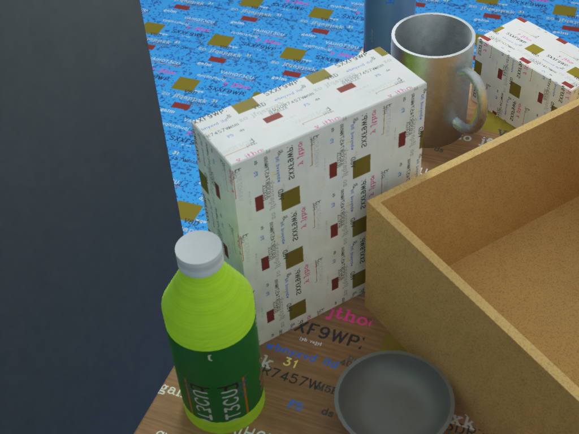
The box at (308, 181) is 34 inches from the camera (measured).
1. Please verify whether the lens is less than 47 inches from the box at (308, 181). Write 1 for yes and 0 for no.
1
